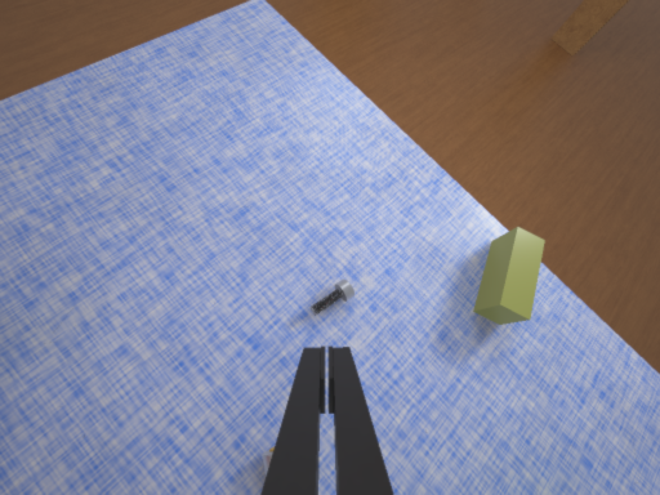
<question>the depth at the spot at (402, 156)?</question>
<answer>The spot at (402, 156) sits about 11.7 in away.</answer>
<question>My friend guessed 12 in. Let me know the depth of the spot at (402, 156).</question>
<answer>About 11.7 in.</answer>
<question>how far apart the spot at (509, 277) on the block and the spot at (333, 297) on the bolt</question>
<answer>I get 5.2 in.</answer>
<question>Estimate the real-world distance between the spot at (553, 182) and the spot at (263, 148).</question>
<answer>I'd say 62.2 in.</answer>
